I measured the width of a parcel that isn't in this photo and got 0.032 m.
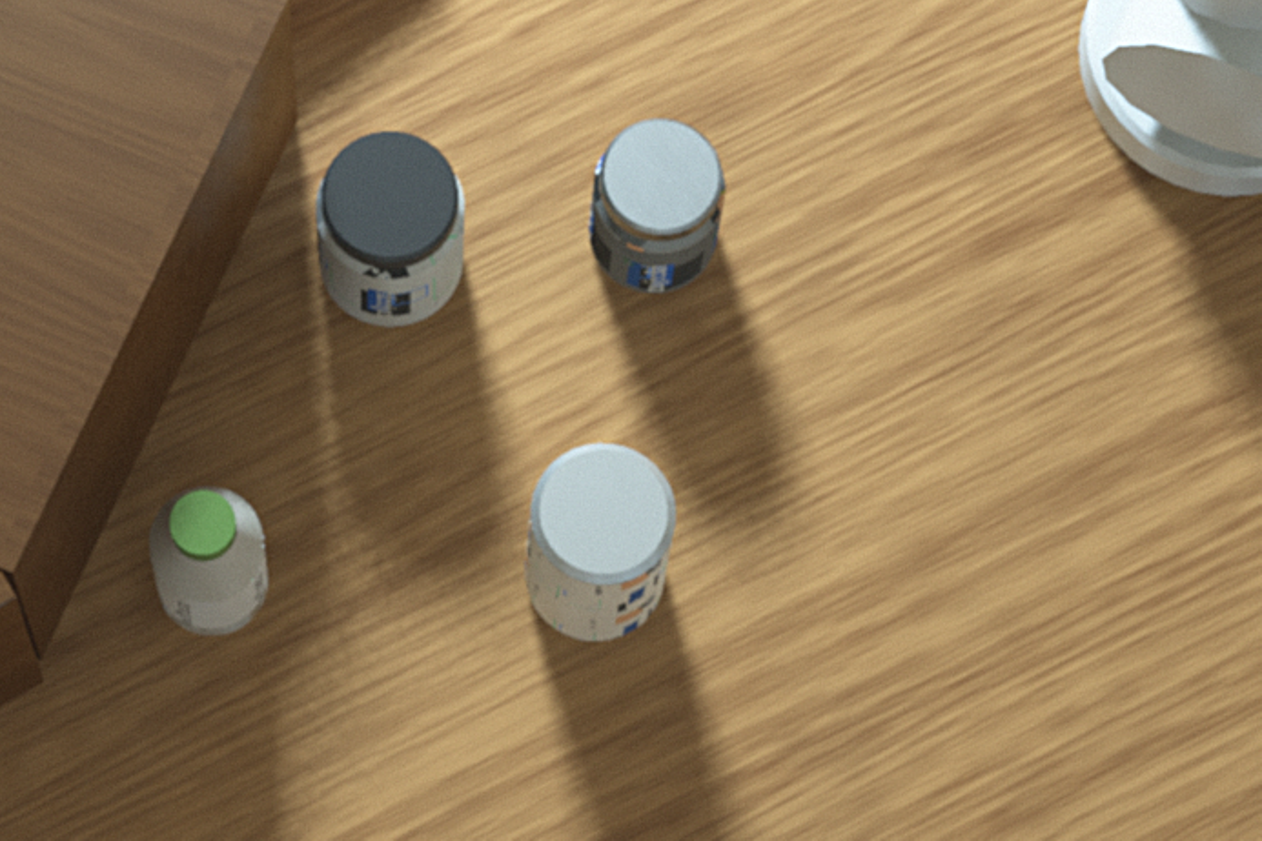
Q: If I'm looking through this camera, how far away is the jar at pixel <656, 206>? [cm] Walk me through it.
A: Physical span: about 6.0 cm
Endpoints: (593, 198), (720, 212)
Span in pixels = sqrt((720 - 593)^2 + (212 - 198)^2) = 128 px
Focal length: about 4940 px
Depth = focal length * physical span / span in pixels = 4940 * 6.0 / 128 = 231.6 cm
